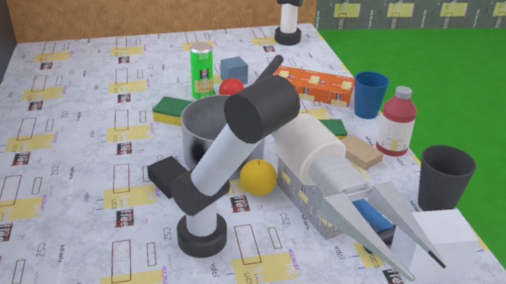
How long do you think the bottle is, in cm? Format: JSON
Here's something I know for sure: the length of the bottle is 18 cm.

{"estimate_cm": 18}

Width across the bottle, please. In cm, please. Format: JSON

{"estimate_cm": 7.7}

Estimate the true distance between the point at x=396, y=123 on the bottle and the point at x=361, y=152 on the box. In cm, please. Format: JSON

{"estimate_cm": 10.8}

